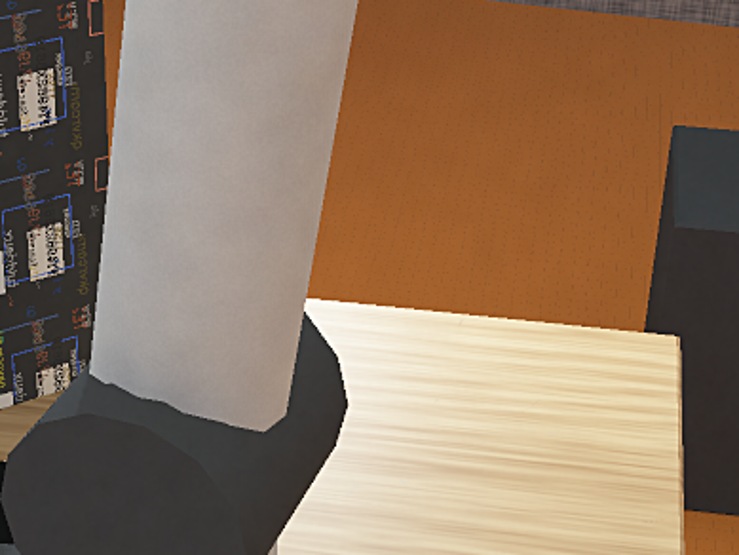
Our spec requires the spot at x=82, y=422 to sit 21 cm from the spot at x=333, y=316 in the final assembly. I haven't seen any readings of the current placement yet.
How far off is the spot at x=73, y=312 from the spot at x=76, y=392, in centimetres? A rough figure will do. approximately 34 cm
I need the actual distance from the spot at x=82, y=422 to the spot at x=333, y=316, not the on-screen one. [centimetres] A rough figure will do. approximately 43 cm
